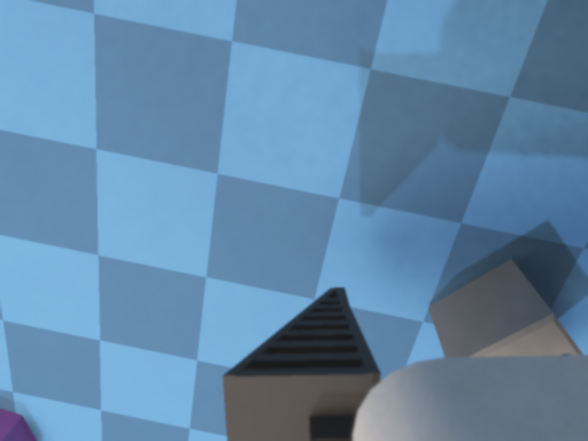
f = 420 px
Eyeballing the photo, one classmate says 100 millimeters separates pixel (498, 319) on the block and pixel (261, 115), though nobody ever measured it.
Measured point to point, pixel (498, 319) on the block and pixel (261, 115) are 102 millimeters apart.
